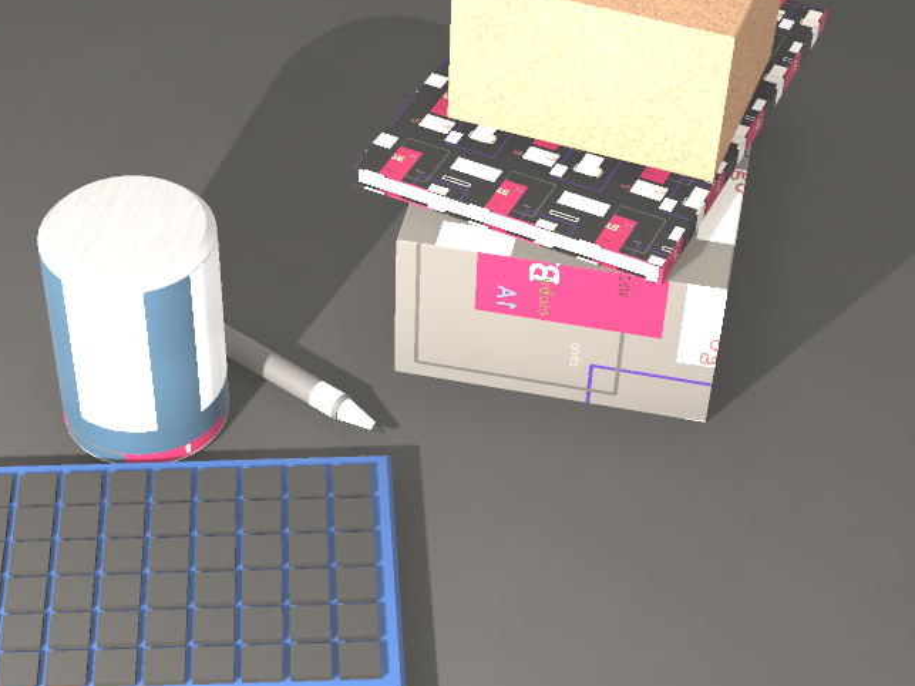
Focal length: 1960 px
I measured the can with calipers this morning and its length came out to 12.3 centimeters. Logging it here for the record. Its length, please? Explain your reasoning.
Physical size = 12.3 cm (as stated)
Answer: 12.3 cm
